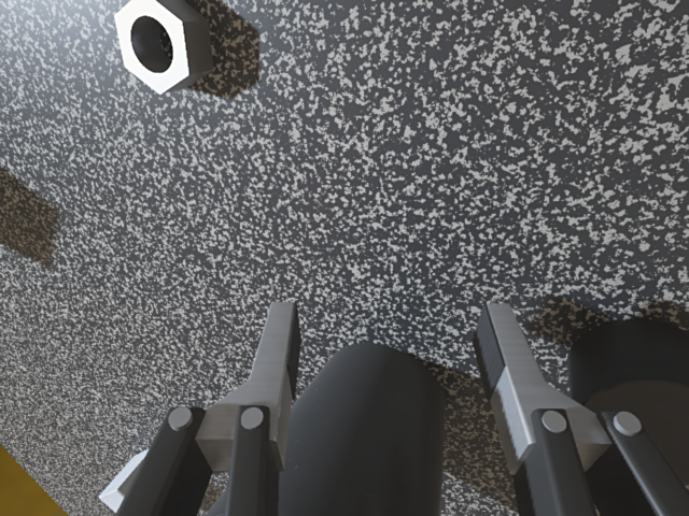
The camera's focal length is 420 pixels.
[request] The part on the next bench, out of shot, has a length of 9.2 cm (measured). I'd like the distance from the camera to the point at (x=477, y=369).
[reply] around 16.8 cm
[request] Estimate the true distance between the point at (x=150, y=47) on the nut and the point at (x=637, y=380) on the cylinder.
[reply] around 18.2 cm
